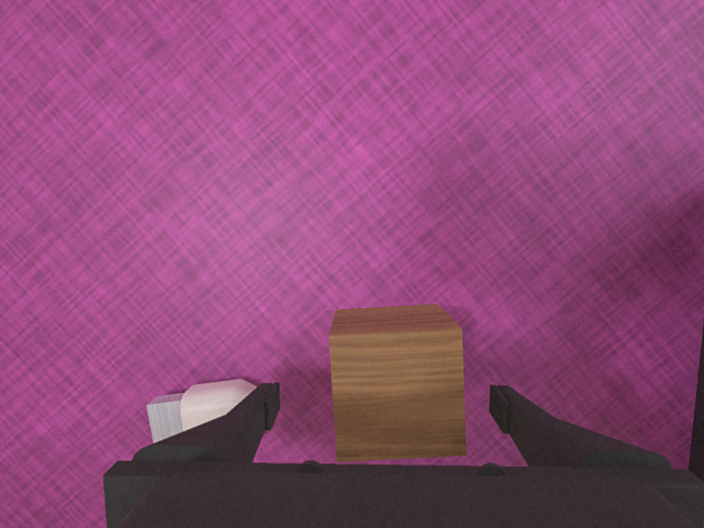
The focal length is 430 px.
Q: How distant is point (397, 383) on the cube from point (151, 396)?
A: approx. 0.098 m
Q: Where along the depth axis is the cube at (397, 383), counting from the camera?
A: approx. 0.12 m
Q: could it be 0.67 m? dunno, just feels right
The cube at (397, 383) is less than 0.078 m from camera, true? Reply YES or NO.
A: NO
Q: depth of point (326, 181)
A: approx. 0.152 m
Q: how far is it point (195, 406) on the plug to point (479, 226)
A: approx. 0.116 m
